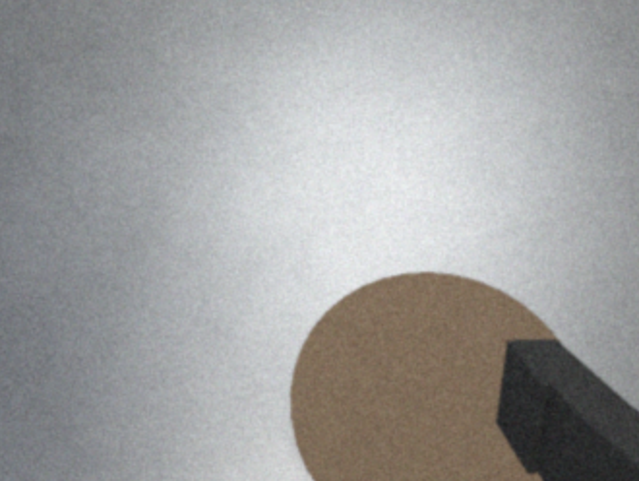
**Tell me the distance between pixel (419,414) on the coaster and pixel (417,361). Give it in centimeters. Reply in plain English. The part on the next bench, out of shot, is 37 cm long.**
2 cm or so.

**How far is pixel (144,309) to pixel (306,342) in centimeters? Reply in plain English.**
Roughly 6.9 cm.

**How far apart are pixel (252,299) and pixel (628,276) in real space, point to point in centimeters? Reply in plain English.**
They're about 14.5 cm apart.

